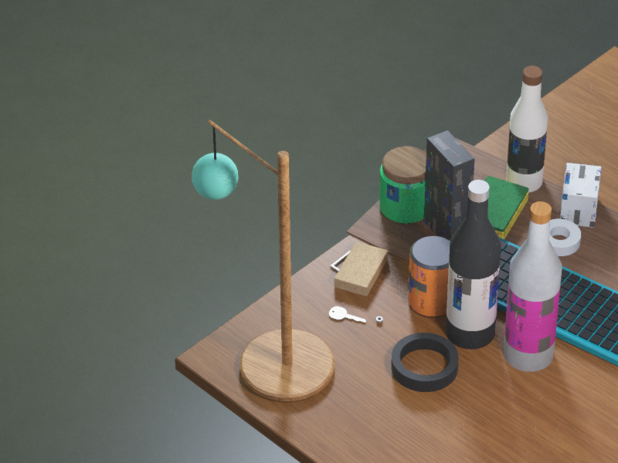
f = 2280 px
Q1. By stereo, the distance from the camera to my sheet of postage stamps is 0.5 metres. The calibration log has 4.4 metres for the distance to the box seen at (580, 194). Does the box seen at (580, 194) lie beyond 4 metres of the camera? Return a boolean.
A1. True

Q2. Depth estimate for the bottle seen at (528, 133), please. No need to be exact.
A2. The depth is 4.4 metres.

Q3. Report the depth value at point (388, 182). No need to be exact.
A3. 4.4 metres.

